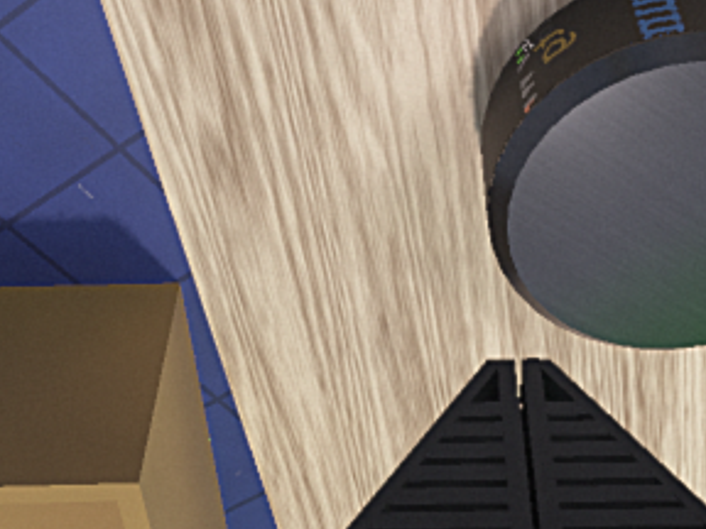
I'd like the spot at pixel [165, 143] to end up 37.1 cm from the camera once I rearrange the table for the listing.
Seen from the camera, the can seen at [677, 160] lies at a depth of 24.9 cm.
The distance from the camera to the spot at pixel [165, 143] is 29.3 cm.
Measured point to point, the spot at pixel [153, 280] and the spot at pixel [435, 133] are 8.4 cm apart.
